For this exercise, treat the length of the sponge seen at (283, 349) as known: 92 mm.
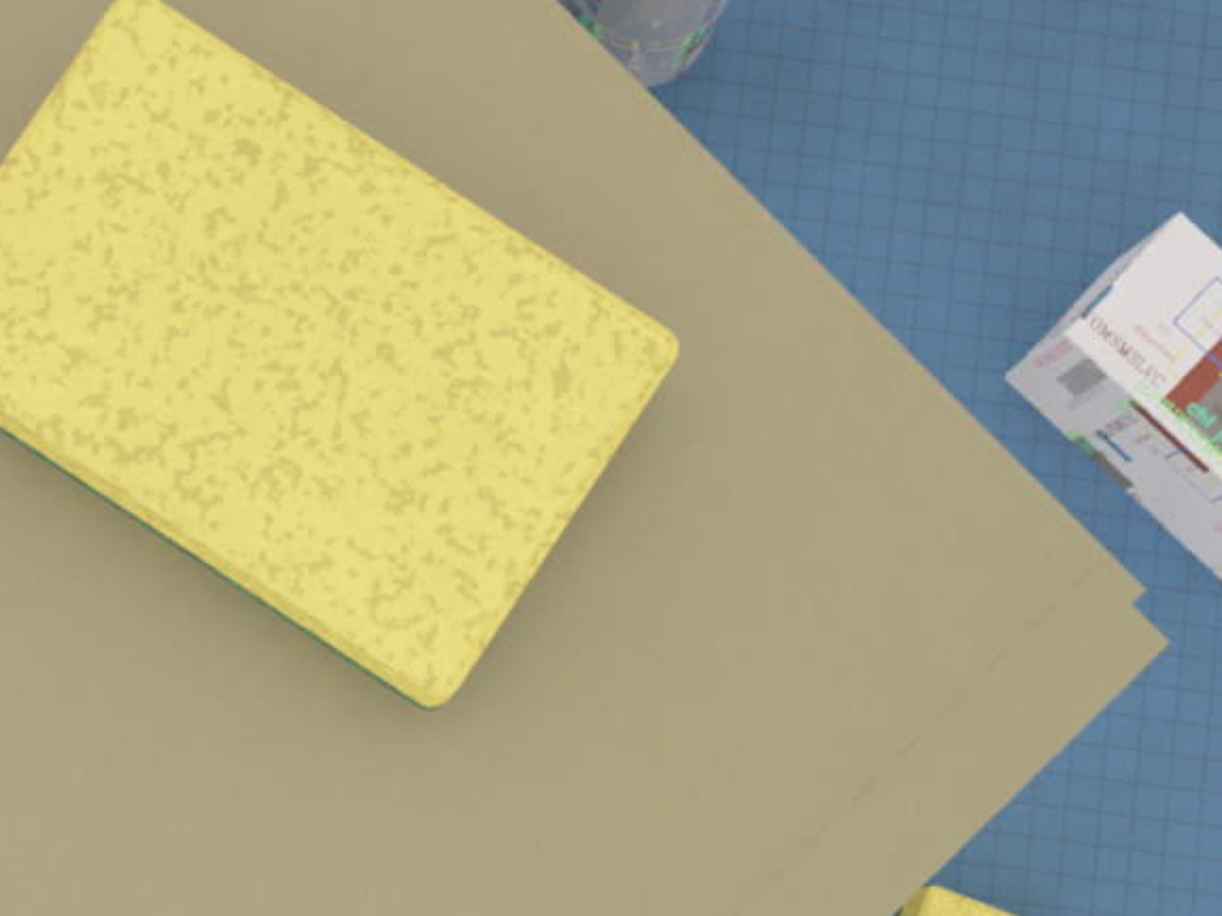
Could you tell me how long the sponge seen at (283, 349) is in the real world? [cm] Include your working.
Physical size = 9.2 cm (given)
So the length is 9.2 cm.
